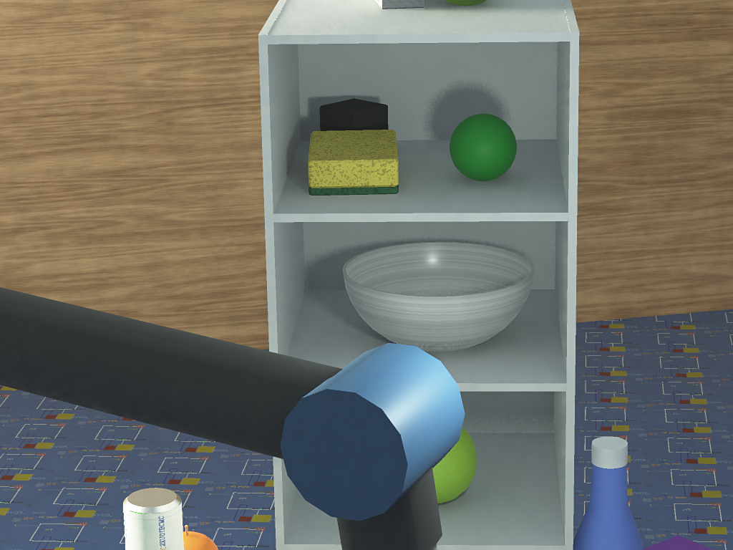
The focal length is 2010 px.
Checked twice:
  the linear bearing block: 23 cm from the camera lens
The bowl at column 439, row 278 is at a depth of 181 cm.
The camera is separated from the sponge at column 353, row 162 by 165.3 cm.
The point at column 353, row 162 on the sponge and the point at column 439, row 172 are 10.5 cm apart.
